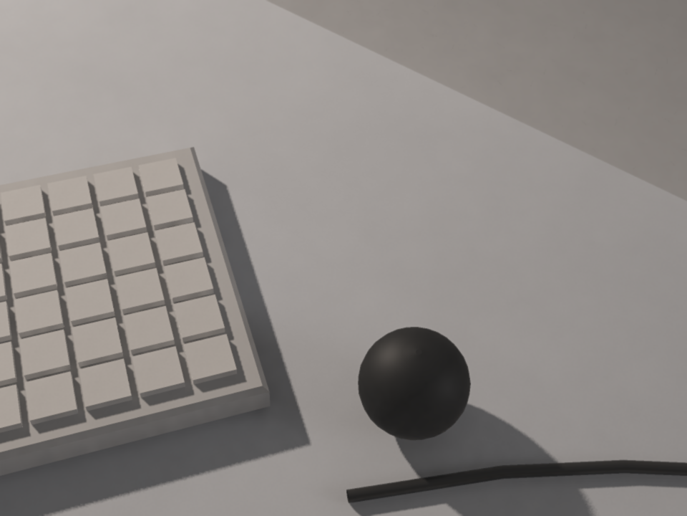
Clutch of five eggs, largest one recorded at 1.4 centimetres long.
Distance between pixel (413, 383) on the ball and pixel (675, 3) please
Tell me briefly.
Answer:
About 178.2 centimetres apart.
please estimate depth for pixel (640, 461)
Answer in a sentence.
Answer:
Its depth is about 34.4 centimetres.
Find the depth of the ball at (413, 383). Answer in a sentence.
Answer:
Its depth is about 32.5 centimetres.
